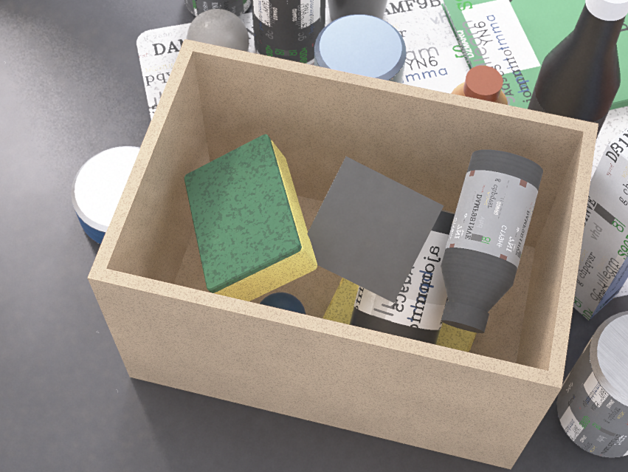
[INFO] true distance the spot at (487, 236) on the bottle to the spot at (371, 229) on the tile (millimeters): 81
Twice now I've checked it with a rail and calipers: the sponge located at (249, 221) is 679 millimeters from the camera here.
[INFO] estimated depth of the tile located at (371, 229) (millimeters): 688
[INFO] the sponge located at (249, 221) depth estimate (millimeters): 679
